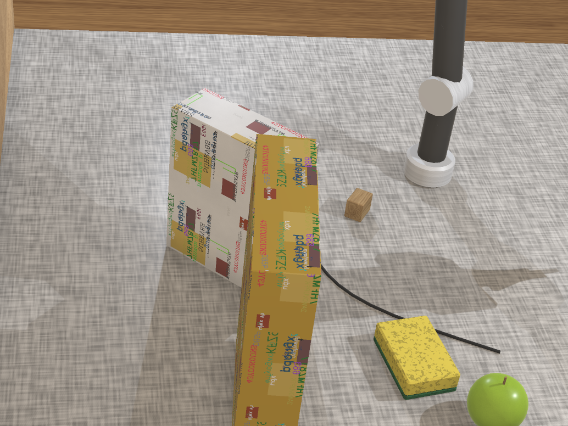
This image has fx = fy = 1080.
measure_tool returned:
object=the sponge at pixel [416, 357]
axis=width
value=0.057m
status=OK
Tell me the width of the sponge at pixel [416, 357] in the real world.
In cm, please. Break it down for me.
Physical span = 5.7 cm (given)
So the width is 5.7 cm.
